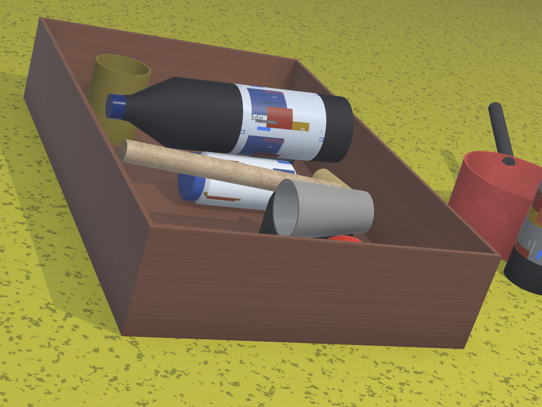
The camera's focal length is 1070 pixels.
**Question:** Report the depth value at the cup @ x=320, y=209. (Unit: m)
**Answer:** roughly 1.164 m

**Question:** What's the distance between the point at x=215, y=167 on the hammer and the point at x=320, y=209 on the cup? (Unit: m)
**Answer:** roughly 0.132 m

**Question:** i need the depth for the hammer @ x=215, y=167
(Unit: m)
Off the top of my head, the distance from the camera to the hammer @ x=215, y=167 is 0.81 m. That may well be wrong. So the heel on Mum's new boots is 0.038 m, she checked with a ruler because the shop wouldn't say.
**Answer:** roughly 1.204 m

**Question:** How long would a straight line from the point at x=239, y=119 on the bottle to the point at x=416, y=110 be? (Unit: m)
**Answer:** roughly 0.776 m

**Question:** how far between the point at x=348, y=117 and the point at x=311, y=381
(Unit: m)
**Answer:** roughly 0.434 m

